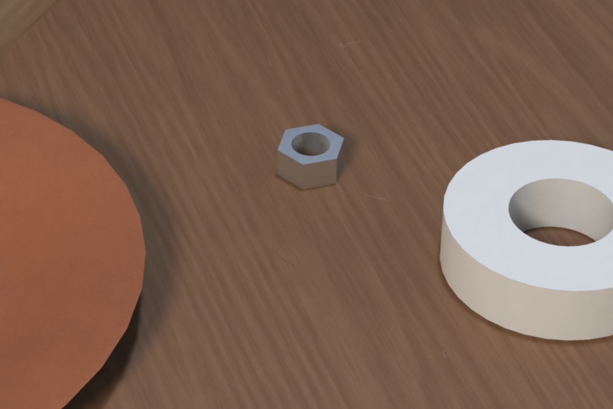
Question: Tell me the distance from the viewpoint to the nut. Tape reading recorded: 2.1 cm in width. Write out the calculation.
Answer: Physical size ~ 2.1 cm (from the question)
Endpoints: (278, 156), (343, 156)
Size in the image = 343 - 278 = 65 px
Focal length ~ 1740 px
Distance = focal length * physical size / size in the image = 1740 * 2.1 / 65 = 56.2 cm
